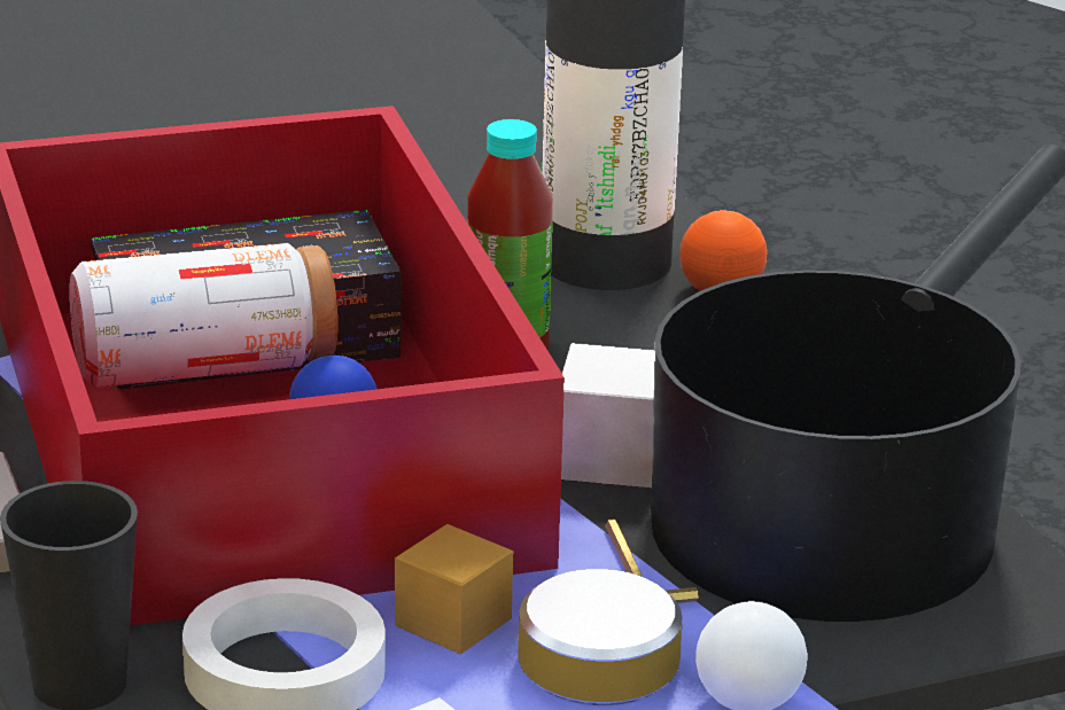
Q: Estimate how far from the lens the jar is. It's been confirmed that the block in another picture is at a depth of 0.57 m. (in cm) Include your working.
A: Actual size ≈ 7.2 cm
Edges: (198, 251), (209, 375)
Size in the image = √((209 - 198)² + (375 - 251)²) = 124 px
Focal length ≈ 2980 px
Depth = focal length × actual size / size in the image = 2980 × 7.2 / 124 = 173.0 cm
